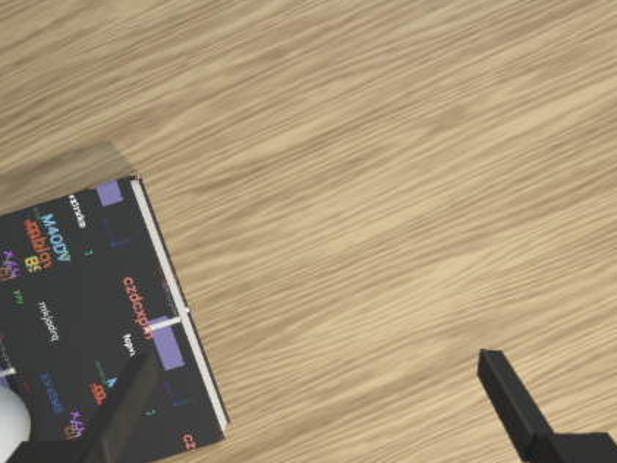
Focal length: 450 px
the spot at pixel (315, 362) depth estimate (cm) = 29
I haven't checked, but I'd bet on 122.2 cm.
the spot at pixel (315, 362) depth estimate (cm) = 29
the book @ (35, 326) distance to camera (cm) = 27
